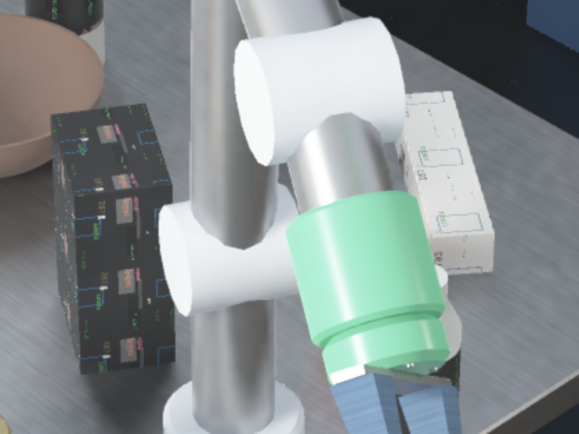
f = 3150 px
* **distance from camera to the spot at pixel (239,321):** 2 metres
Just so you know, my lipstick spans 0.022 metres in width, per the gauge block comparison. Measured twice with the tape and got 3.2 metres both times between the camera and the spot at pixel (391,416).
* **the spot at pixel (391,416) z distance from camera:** 3.2 metres
